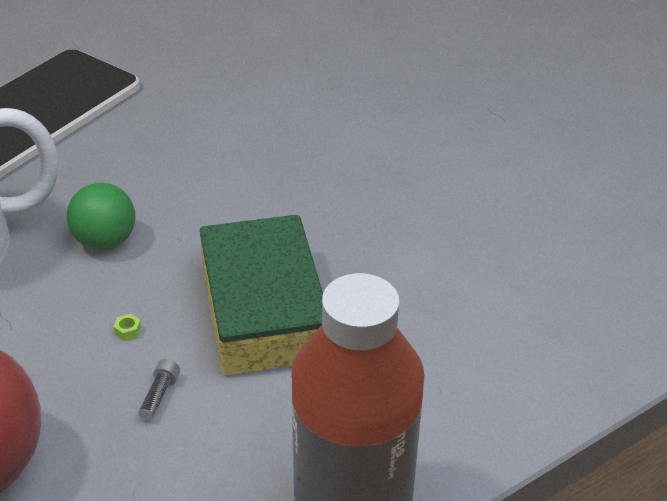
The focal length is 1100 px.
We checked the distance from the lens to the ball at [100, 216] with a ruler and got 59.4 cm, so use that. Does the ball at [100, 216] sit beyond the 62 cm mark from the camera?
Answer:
No
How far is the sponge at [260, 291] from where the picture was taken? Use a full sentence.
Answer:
In camera coordinates, the sponge at [260, 291] has a depth of 55.1 cm.
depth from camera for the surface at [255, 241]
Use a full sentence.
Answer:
The depth at the surface at [255, 241] is 58.1 cm.
